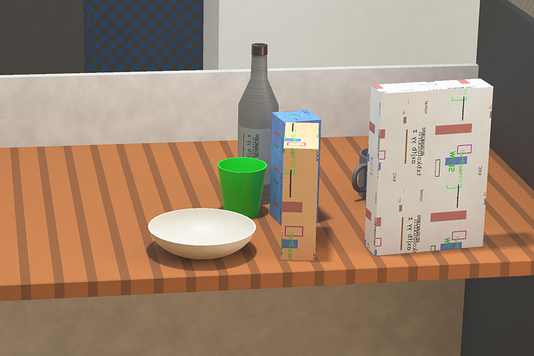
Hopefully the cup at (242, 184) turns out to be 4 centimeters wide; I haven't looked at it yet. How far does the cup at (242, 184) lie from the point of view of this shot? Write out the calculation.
Physical span ≈ 7.9 cm
Edge pixels: (220, 183), (262, 190)
Span in the image = sqrt((262 - 220)^2 + (190 - 183)^2) = 43 px
Focal length ≈ 1610 px
Depth = focal length * physical span / span in the image = 1610 * 7.9 / 43 = 295.8 cm
